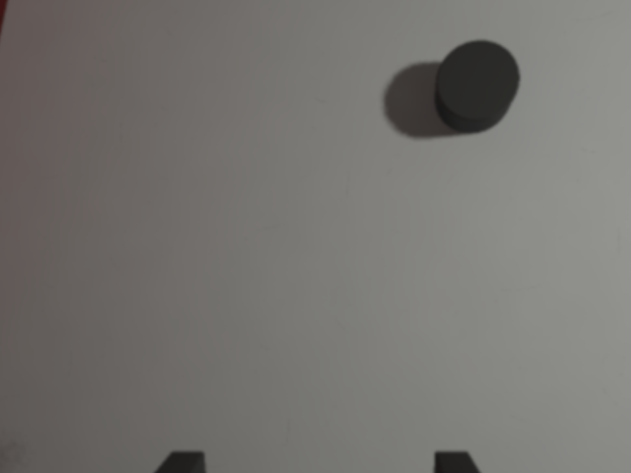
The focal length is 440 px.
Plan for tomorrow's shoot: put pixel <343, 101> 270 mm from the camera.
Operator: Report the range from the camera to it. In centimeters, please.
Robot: 31.7
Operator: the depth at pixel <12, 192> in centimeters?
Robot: 37.4
